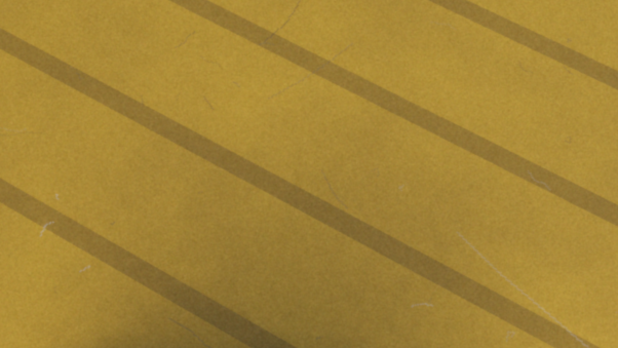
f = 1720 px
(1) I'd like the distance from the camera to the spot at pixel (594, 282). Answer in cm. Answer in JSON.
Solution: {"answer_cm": 42.4}
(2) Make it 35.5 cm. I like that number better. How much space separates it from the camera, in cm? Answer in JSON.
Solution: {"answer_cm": 42.4}
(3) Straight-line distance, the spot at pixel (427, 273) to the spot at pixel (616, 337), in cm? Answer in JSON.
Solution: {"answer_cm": 4.7}
